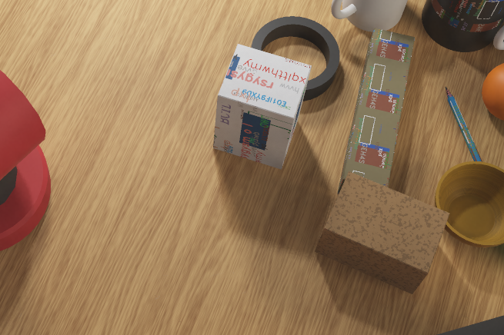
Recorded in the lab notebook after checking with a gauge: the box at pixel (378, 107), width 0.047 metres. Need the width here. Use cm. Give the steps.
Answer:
Actual size = 4.7 cm (as stated)
No estimate is needed, so the answer is 4.7 cm.
